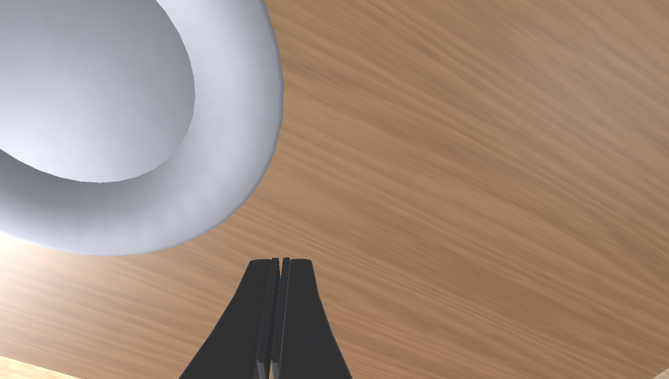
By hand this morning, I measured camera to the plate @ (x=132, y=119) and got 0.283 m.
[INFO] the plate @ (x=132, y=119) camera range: 0.283 m.
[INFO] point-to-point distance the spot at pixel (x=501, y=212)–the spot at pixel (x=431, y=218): 0.05 m.
